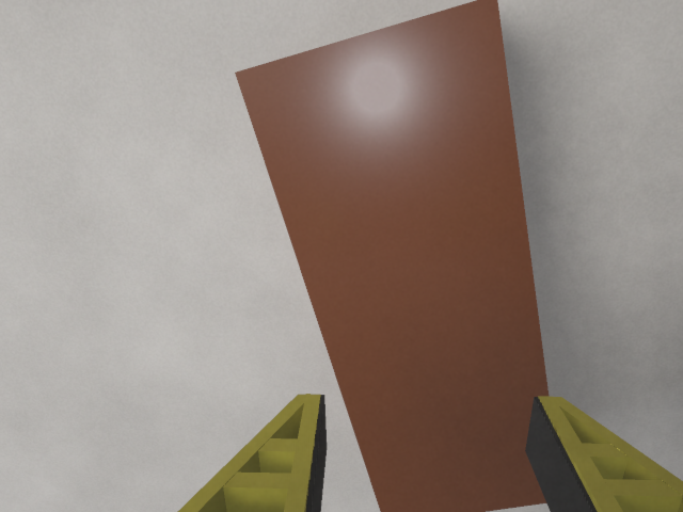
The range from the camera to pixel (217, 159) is 13.6cm.
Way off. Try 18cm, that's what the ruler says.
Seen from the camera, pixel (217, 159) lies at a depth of 18cm.
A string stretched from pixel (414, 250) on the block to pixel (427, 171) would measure 2.5cm.
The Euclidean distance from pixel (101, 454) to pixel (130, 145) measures 16.2cm.
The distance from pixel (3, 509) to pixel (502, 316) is 28.8cm.
